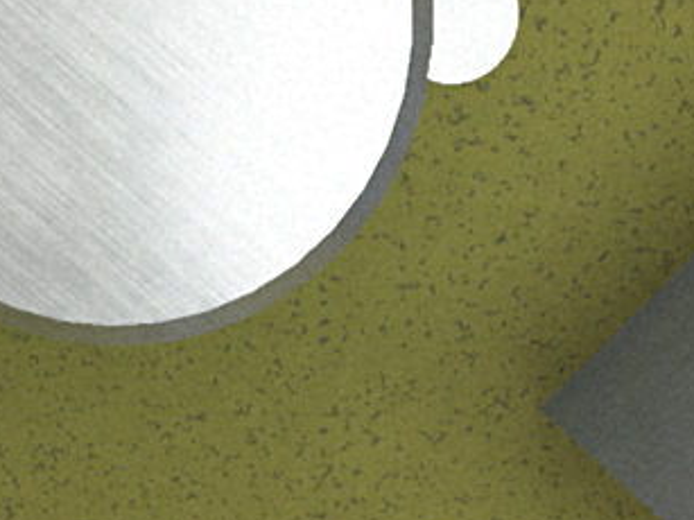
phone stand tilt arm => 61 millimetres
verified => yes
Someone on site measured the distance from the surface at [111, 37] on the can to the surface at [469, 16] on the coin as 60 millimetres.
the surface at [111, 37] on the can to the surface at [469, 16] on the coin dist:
60 millimetres.
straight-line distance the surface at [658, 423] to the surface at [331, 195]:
57 millimetres.
